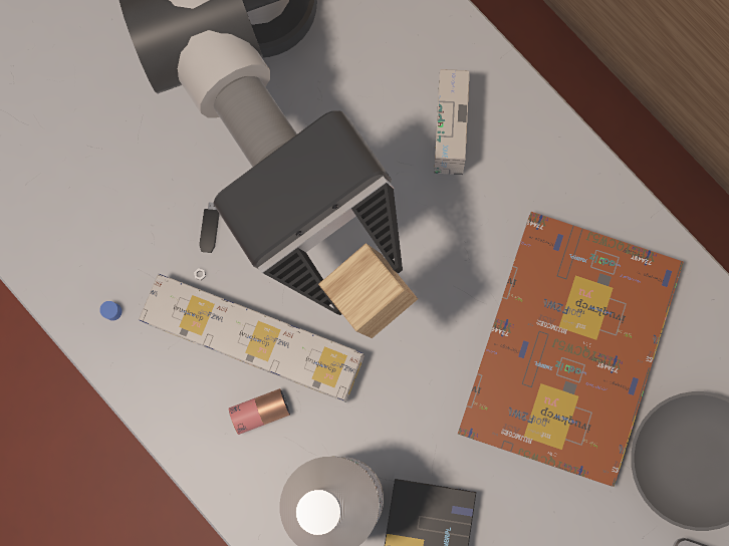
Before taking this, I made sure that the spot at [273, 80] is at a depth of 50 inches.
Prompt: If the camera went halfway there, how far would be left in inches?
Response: 25

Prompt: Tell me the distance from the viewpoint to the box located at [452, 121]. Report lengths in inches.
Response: 46.8

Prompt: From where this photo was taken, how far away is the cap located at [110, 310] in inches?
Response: 48.3

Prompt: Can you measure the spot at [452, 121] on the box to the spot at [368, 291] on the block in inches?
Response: 10.7

